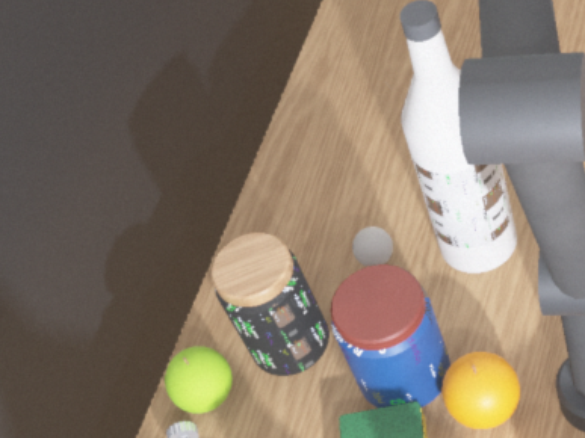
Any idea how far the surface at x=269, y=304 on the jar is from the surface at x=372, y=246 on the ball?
15.4 centimetres

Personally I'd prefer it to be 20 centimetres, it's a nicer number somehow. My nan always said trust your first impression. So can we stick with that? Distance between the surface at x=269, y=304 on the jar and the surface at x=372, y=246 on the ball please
15.4 centimetres

